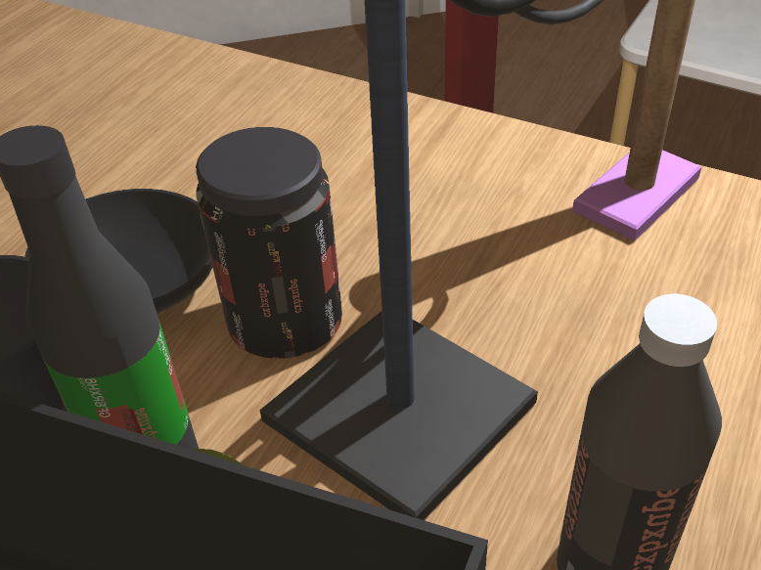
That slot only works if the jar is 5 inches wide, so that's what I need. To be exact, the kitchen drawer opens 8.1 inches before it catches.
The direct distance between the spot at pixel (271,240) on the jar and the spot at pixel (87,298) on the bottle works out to 5 inches.
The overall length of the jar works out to 6 inches.
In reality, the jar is 3 inches wide.
